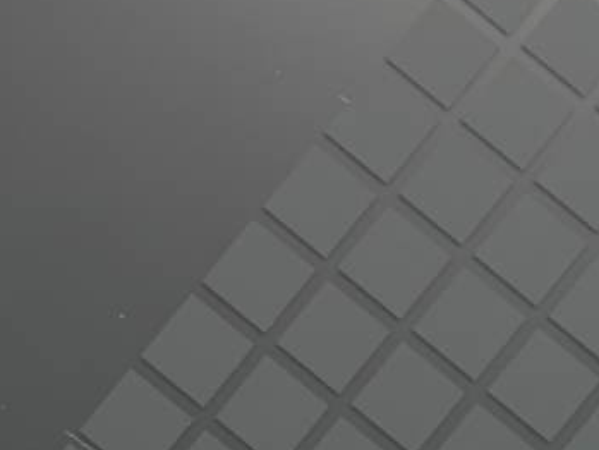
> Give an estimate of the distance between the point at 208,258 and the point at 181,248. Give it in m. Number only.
0.006
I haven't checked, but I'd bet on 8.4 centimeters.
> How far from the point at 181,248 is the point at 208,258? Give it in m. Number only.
0.006
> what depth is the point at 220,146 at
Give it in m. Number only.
0.607
